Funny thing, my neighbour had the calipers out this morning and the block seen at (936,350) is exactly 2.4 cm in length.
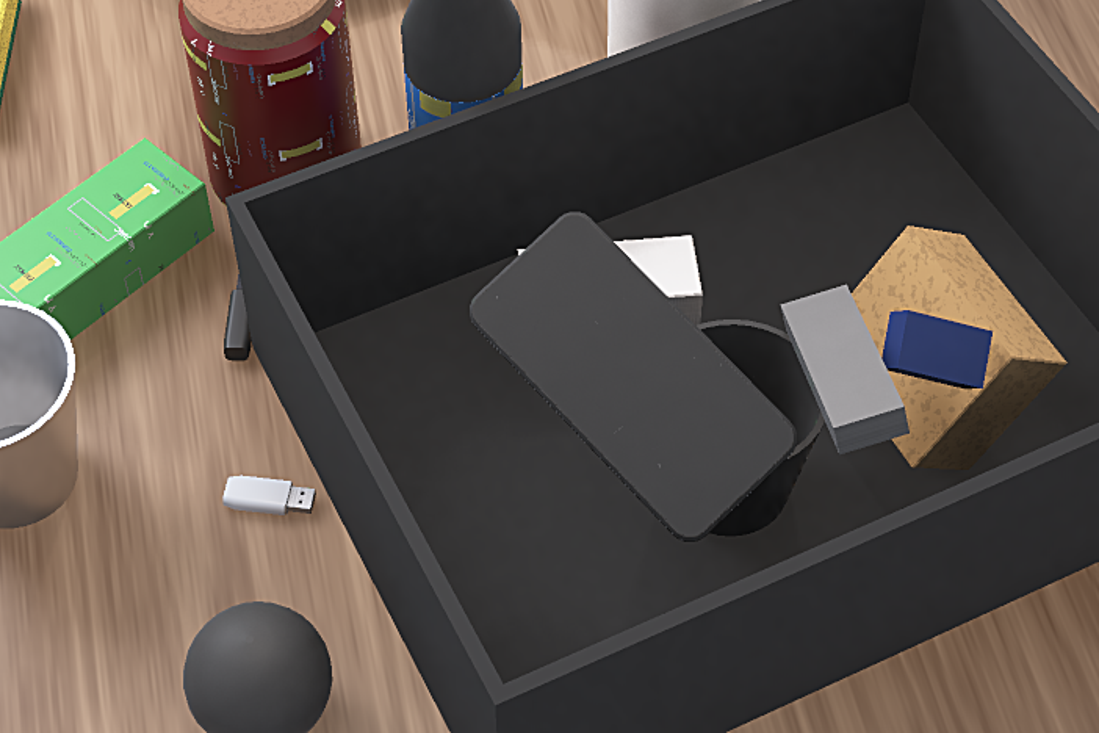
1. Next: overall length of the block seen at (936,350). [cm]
2.4
